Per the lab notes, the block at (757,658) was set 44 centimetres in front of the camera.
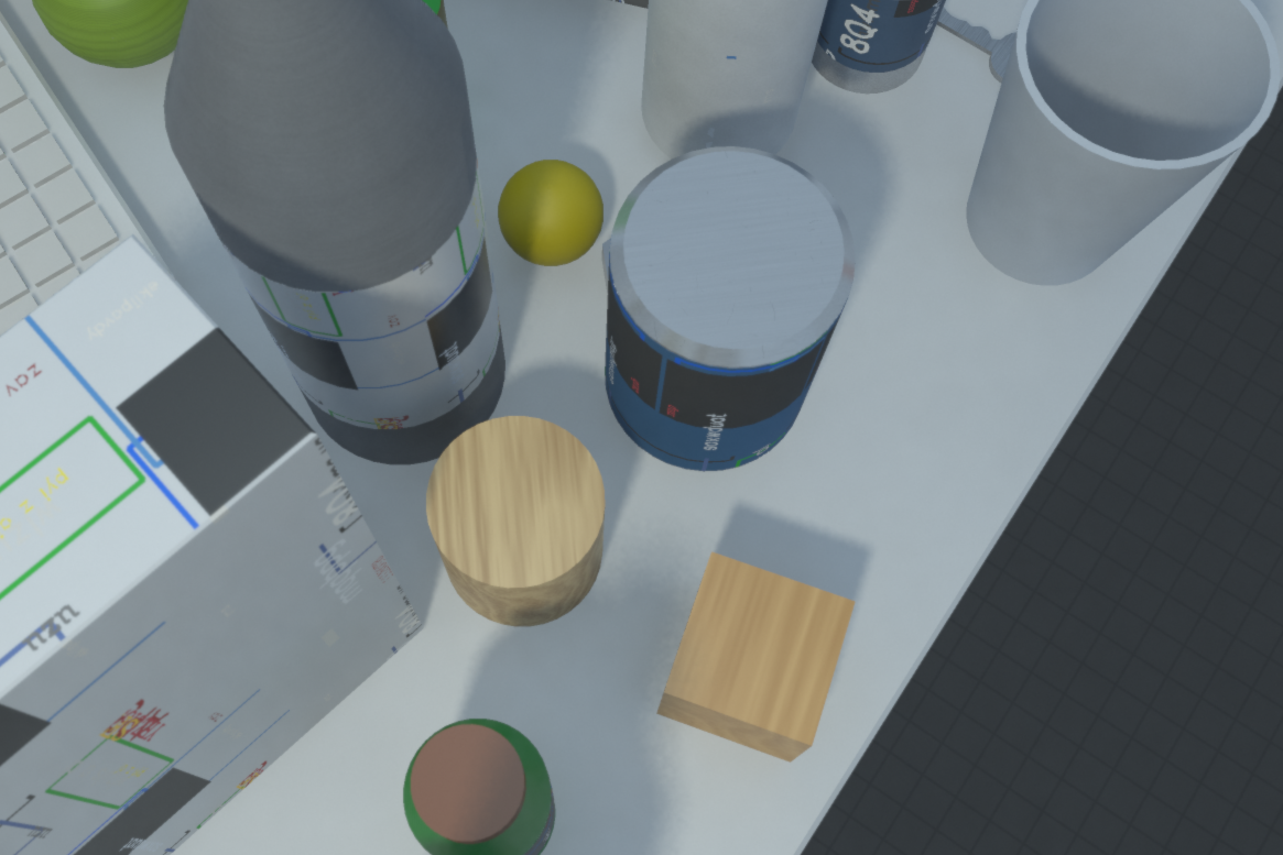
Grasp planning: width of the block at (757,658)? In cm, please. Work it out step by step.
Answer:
Distance from the camera ≈ 44.0 cm (from the question)
Endpoints: (684, 634), (830, 684)
Size in the image = sqrt((830 - 684)^2 + (684 - 634)^2) = 154 px
Focal length ≈ 1400 px
Actual size = distance from the camera * size in the image / focal length = 44.0 * 154 / 1400 = 4.8 cm
